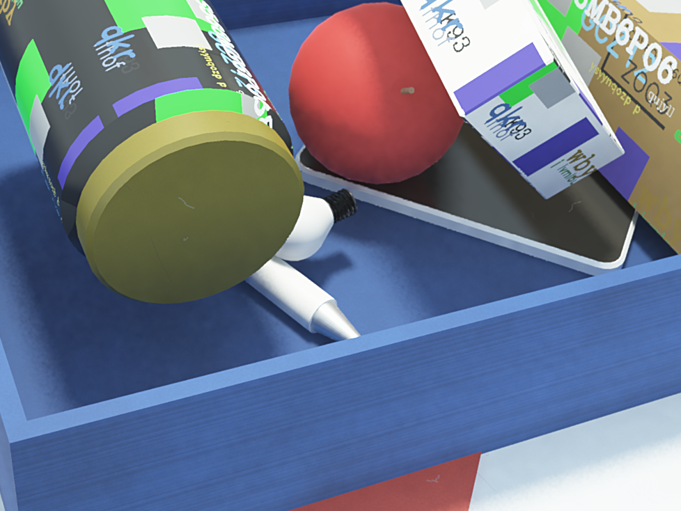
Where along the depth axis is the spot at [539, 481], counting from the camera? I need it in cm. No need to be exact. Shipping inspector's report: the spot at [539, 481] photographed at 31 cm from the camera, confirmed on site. 31 cm.
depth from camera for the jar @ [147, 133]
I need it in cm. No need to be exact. 27 cm.
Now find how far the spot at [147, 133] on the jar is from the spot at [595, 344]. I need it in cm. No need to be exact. 12 cm.
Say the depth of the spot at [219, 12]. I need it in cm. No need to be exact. 45 cm.
